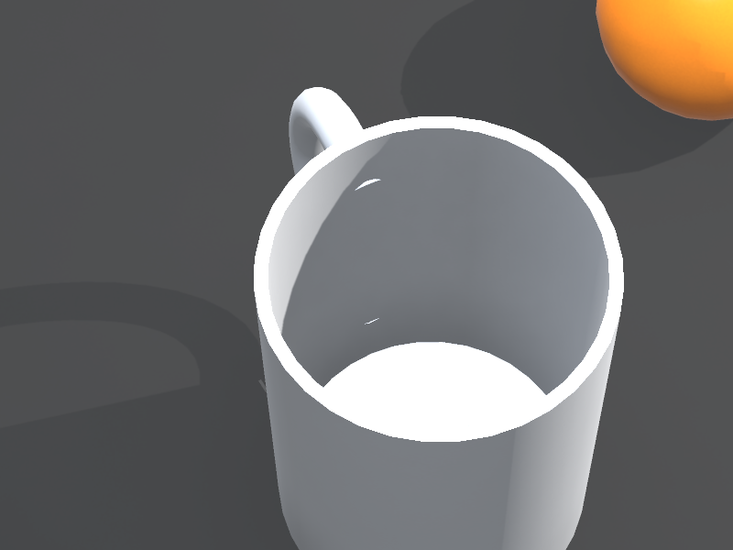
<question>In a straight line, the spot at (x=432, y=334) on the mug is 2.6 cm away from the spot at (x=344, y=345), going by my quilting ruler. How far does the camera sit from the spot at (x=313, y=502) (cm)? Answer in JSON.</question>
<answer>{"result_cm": 50.9}</answer>
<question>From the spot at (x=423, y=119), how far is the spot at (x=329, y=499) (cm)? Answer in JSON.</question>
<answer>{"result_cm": 8.9}</answer>
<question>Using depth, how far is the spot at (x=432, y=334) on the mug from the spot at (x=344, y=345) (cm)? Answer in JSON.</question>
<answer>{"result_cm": 2.6}</answer>
